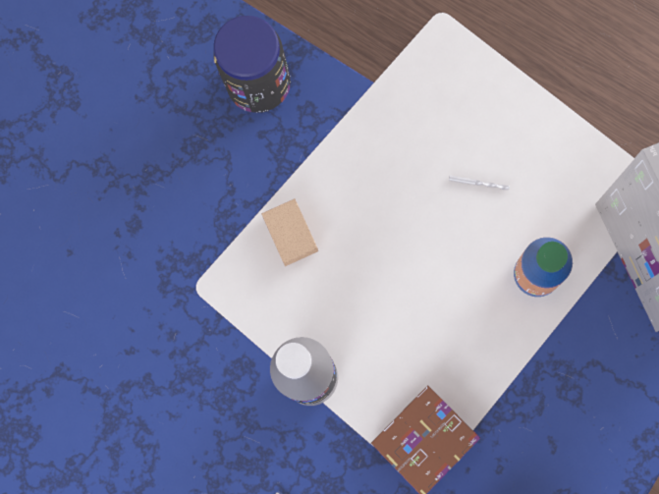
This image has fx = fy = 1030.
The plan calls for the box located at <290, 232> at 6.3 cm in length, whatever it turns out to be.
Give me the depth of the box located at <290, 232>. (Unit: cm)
Around 114.1 cm.
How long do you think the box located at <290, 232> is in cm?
Around 6.6 cm.
